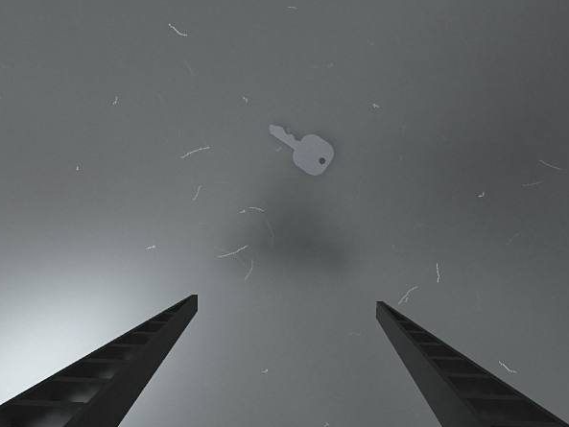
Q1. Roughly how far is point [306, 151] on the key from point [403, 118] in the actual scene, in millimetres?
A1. About 62 millimetres

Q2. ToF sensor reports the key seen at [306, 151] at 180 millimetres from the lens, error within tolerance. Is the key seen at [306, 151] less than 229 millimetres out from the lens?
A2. Yes

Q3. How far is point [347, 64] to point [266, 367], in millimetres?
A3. About 192 millimetres

